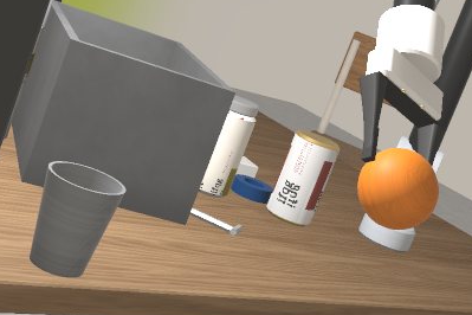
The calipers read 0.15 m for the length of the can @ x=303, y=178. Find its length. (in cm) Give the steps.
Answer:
Physical size = 15.0 cm (given)
No estimate is needed, so the answer is 15.0 cm.
